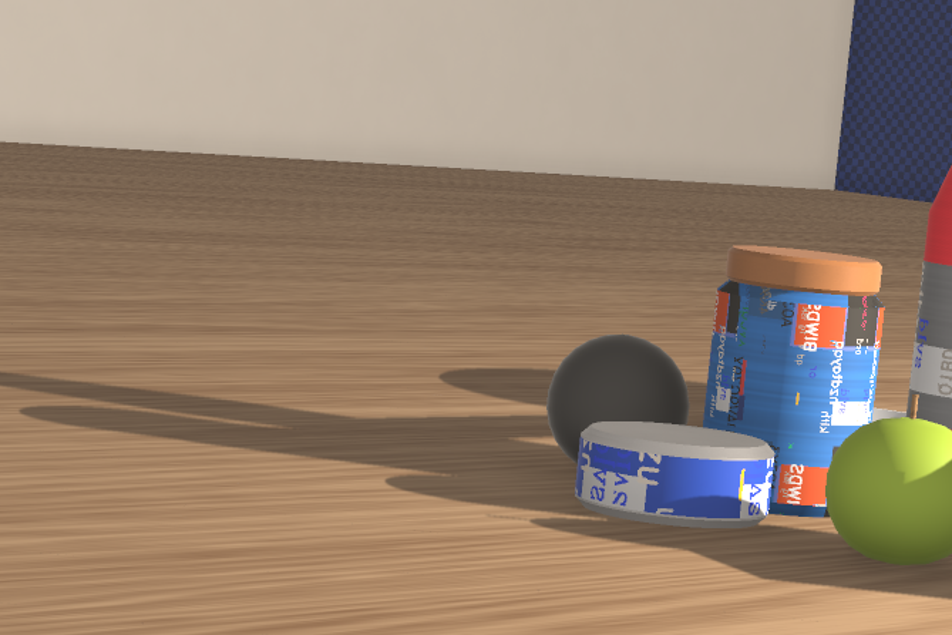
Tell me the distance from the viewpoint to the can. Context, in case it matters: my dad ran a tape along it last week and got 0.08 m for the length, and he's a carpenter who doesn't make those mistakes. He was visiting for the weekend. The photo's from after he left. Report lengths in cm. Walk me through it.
Actual size ≈ 8.0 cm (your figure)
Opposite edges: (578, 465), (770, 484)
Size in pixels = √((770 − 578)² + (484 − 465)²) = 193 px
Focal length ≈ 3450 px
Depth = focal length × actual size / size in pixels = 3450 × 8.0 / 193 = 143.0 cm
